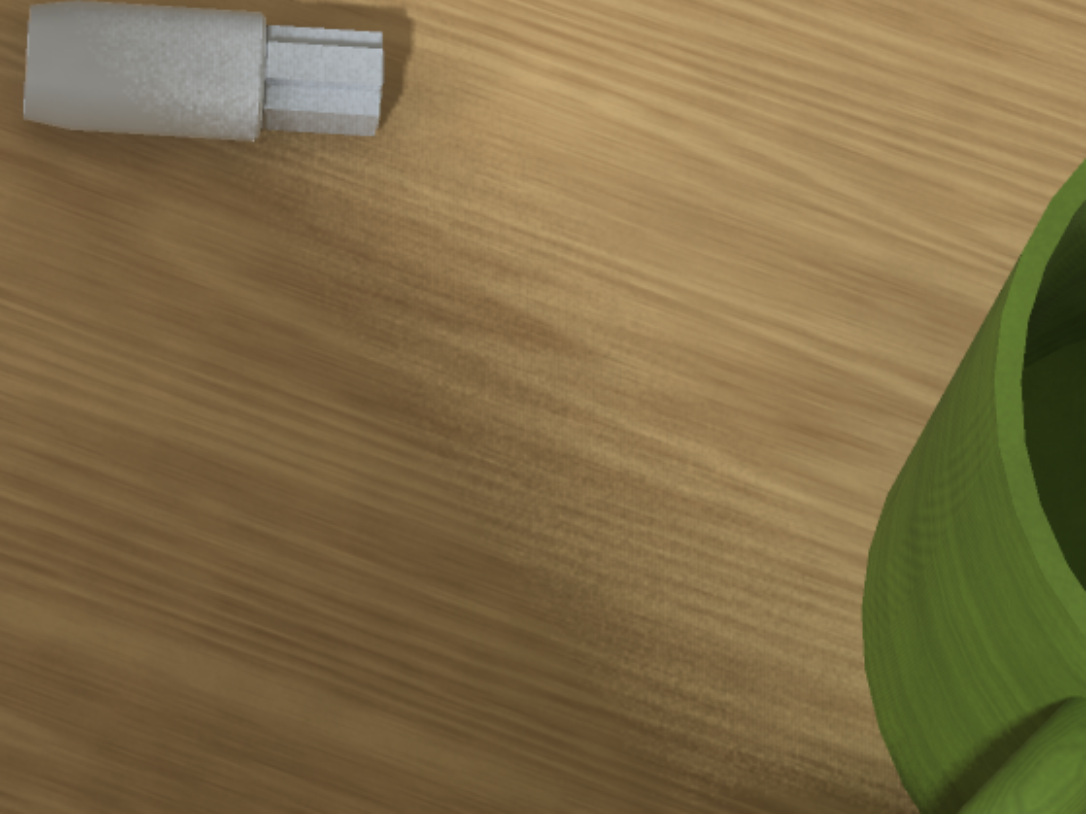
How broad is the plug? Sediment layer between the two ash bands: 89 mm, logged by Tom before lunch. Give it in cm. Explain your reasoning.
Depth: about 69.9 cm
Endpoints: (200, 136), (208, 8)
Apparent size = sqrt((208 - 200)^2 + (136 - 8)^2) = 128 px
Focal length: about 5530 px
True size = depth * apparent size / focal length = 69.9 * 128 / 5530 = 1.6 cm
